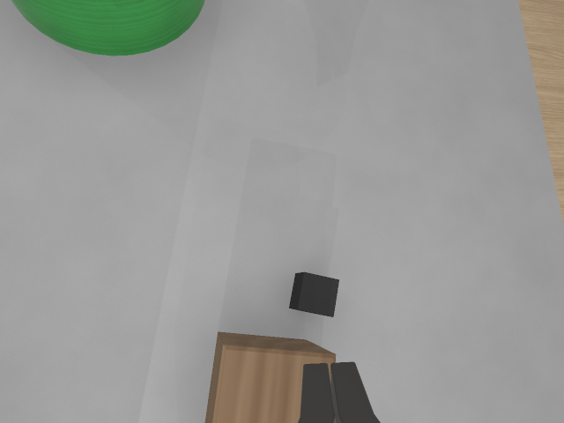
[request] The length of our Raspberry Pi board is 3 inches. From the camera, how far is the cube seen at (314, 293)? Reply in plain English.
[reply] Along the camera's viewing axis, the cube seen at (314, 293) is 7 inches out.
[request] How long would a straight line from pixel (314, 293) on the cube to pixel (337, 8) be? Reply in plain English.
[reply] As the crow flies, pixel (314, 293) on the cube to pixel (337, 8) is 8 inches.
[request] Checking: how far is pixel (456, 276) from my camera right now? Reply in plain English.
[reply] The range from the camera to pixel (456, 276) is 9 inches.
